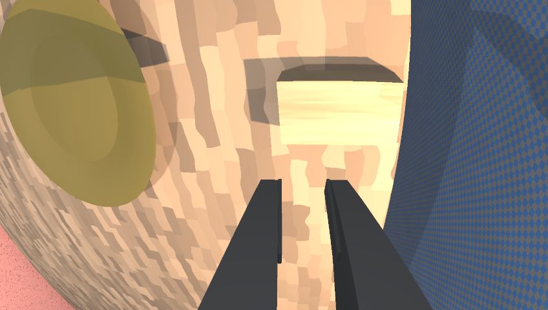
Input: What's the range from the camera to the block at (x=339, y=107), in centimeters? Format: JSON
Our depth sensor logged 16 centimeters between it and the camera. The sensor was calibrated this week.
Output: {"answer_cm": 16}
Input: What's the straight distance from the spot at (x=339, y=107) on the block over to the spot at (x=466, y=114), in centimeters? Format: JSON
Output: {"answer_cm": 36.2}
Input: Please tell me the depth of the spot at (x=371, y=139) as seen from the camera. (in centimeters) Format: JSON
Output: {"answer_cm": 16.8}
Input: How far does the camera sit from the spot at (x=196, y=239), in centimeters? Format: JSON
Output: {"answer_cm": 29.3}
